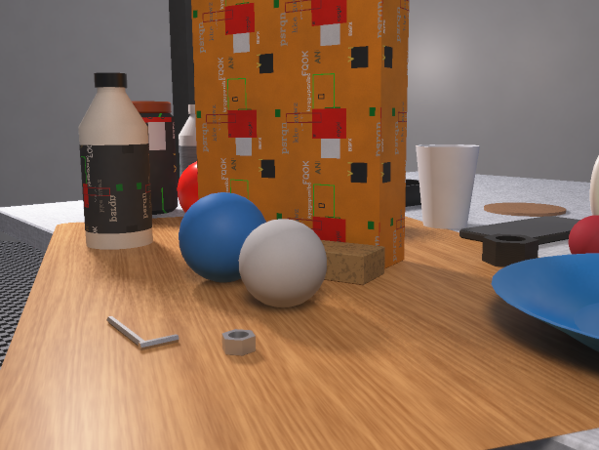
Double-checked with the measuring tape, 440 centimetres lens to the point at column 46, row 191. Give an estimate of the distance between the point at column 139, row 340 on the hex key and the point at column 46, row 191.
Approximately 437.3 centimetres.

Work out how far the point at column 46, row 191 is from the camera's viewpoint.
440 centimetres.

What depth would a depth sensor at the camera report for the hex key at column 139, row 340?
Approximately 37.4 centimetres.

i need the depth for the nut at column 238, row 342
Approximately 35.8 centimetres.

